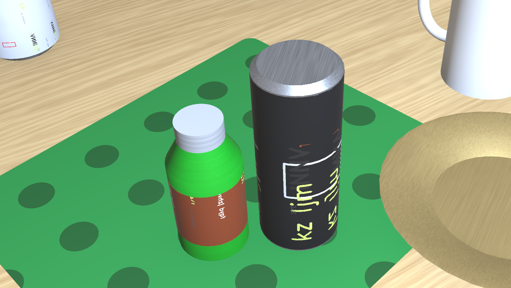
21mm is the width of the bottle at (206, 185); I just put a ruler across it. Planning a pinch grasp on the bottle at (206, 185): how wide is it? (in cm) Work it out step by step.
Real size = 2.1 cm (from the question)
No estimate is needed, so the answer is 2.1 cm.
